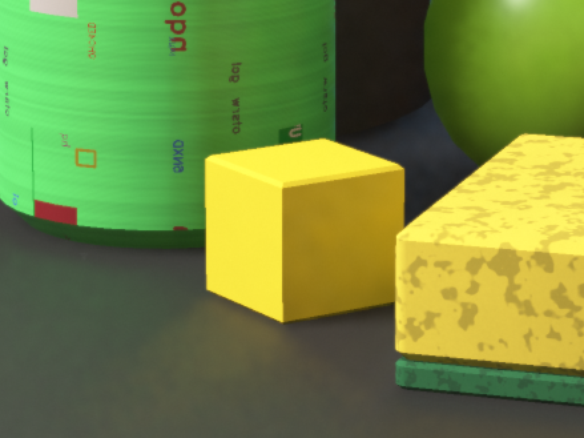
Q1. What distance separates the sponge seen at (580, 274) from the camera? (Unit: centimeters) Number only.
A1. 65.8

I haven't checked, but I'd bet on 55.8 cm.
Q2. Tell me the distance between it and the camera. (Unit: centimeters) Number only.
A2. 65.8

